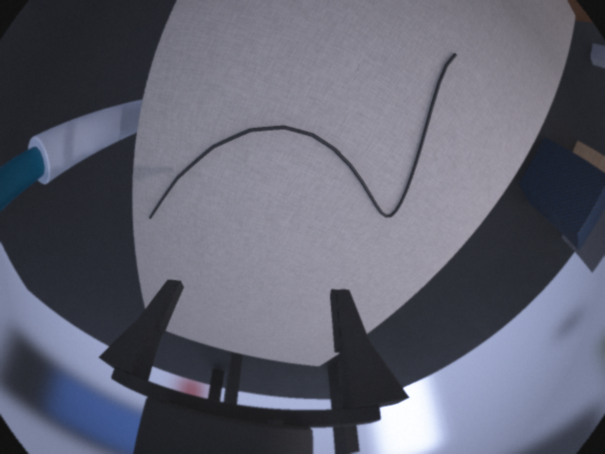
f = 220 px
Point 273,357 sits 20.9 inches from the camera.
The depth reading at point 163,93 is 6.8 inches.
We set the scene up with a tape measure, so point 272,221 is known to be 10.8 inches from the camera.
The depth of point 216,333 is 17.8 inches.
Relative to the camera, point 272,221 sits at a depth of 10.8 inches.
